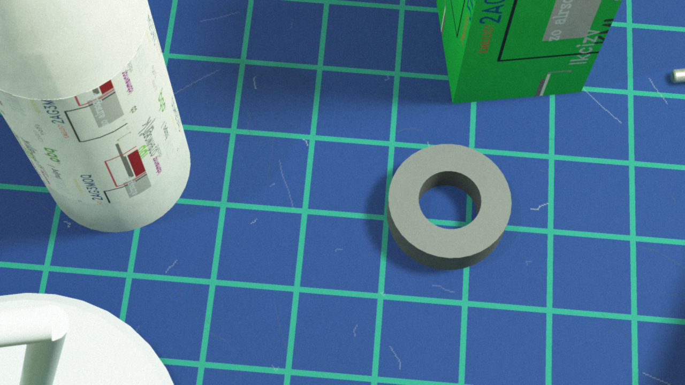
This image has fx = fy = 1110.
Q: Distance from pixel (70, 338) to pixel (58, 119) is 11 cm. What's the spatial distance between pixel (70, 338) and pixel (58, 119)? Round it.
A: 11 cm
